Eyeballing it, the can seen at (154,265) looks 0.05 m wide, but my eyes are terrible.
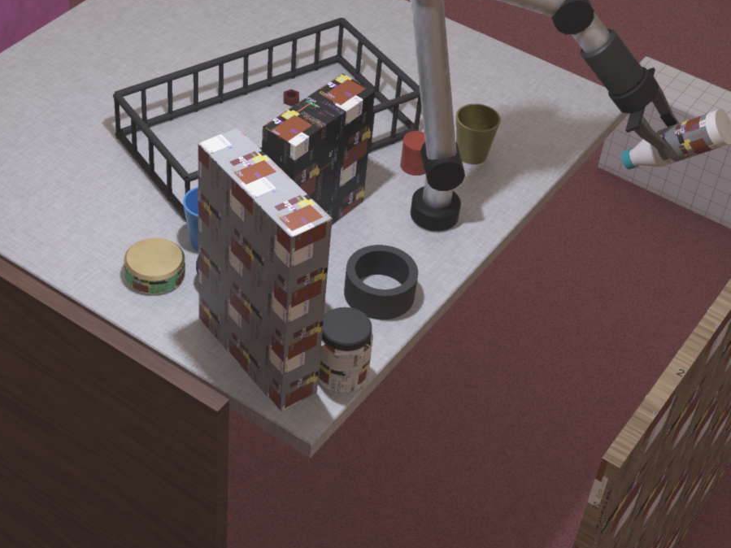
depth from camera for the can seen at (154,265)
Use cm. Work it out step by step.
Real size ≈ 8.3 cm
Edges: (124, 265), (184, 265)
Size in pixels = 184 - 124 = 60 px
Focal length ≈ 1340 px
Distance from the camera = focal length * real size / size in pixels = 1340 * 8.3 / 60 = 185.4 cm
